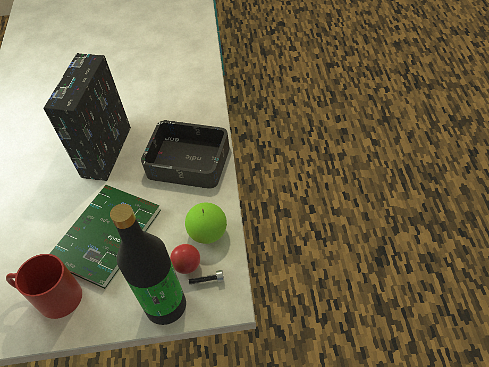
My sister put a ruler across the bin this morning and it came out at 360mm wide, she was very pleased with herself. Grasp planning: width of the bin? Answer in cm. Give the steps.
True size = 36.0 cm (your figure)
So the width is 36.0 cm.
